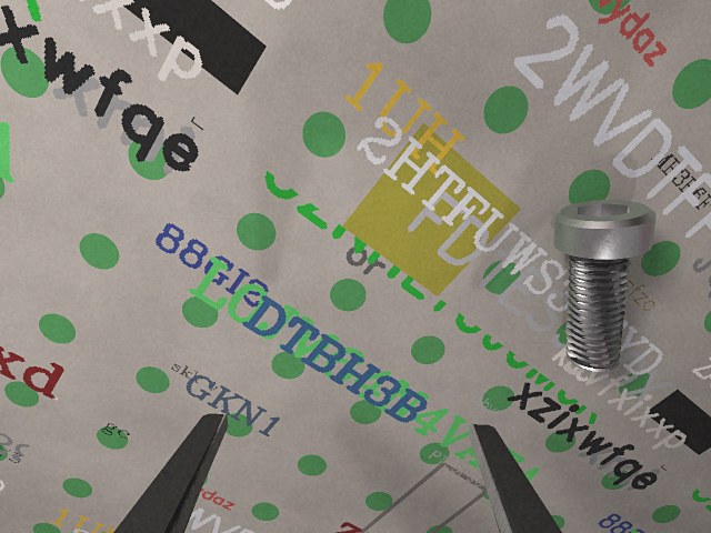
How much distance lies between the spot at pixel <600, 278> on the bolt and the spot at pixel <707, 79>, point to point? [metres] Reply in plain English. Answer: That's roughly 0.08 m.
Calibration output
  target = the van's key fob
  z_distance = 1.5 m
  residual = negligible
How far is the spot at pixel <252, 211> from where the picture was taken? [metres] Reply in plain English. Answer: Depth: 0.15 m.
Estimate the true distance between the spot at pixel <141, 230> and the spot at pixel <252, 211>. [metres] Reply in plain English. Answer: They're about 0.05 m apart.
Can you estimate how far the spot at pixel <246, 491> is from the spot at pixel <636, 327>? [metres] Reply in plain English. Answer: Looks like 0.22 m.
